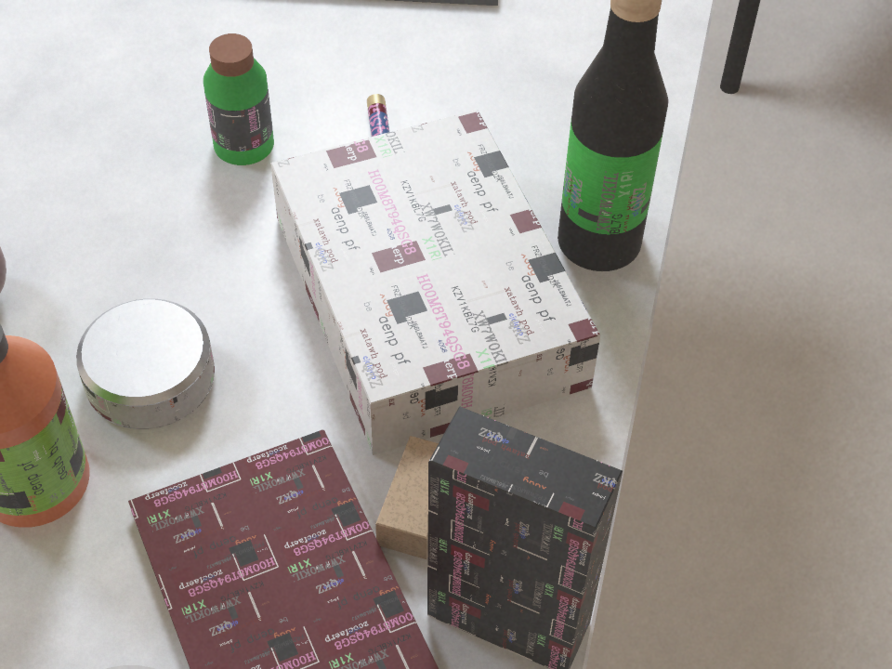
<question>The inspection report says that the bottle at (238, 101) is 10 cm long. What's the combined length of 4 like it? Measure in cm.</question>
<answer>40</answer>
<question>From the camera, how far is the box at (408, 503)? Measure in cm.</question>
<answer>86.5</answer>
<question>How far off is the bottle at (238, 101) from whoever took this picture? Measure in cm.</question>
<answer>101.2</answer>
